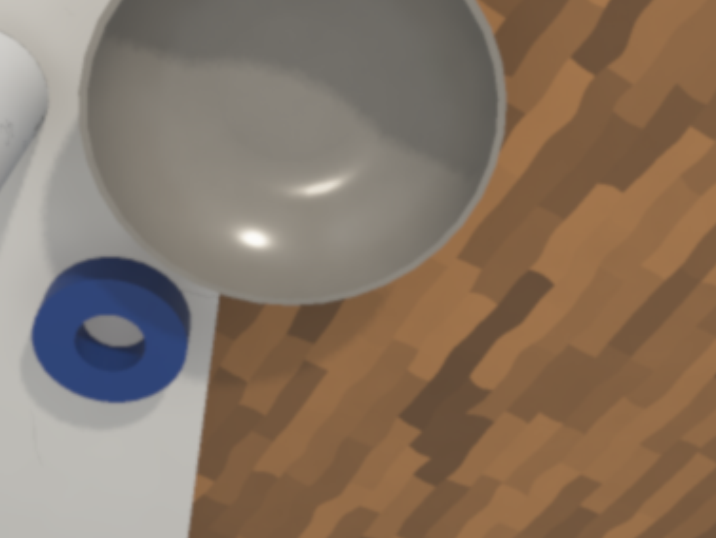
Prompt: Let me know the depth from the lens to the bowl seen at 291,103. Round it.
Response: 33 cm

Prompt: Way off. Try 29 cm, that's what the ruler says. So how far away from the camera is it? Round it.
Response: 29 cm

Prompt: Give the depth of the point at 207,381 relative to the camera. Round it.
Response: 36 cm

